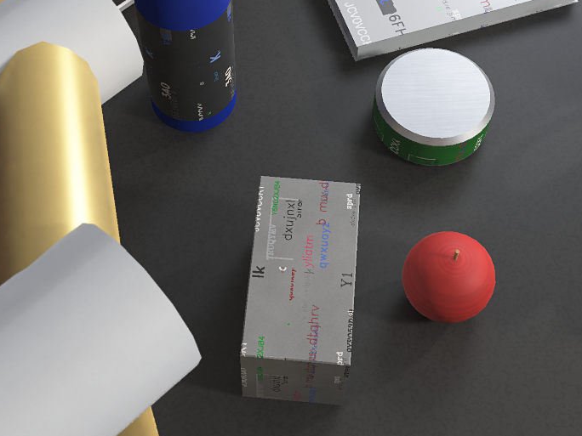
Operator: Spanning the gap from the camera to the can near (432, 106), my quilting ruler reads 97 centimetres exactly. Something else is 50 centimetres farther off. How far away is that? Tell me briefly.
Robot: It works out to 147 centimetres.
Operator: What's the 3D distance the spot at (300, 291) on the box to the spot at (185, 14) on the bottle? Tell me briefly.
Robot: 24.3 centimetres
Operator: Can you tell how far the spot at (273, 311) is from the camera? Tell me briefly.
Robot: The depth is 81.6 centimetres.
